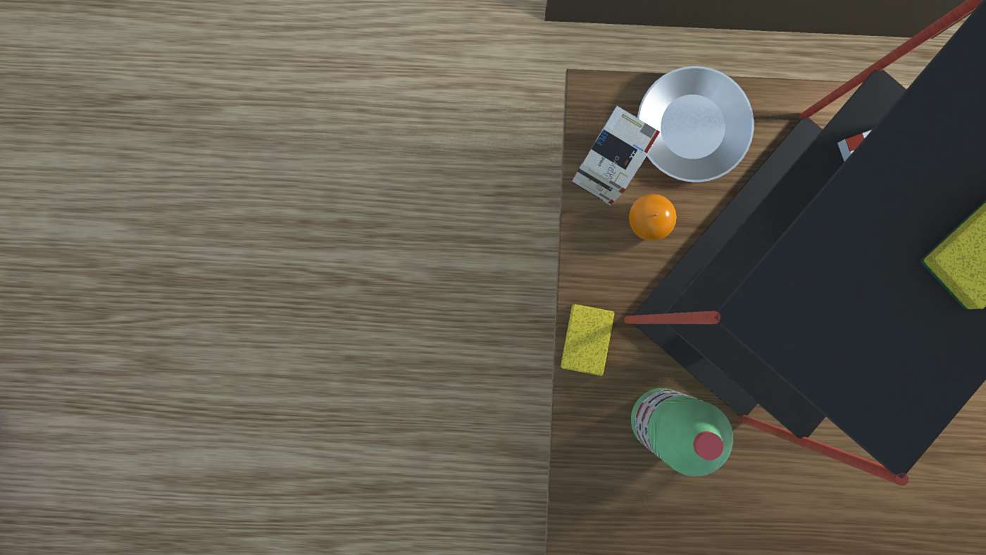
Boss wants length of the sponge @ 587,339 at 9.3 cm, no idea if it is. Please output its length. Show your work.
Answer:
Depth ≈ 140.4 cm
Opposite edges: (581, 371), (593, 308)
Apparent size = √((593 - 581)² + (371 - 308)²) = 64 px
Focal length ≈ 1020 px
Physical size = depth × apparent size / focal length = 140.4 × 64 / 1020 = 8.8 cm
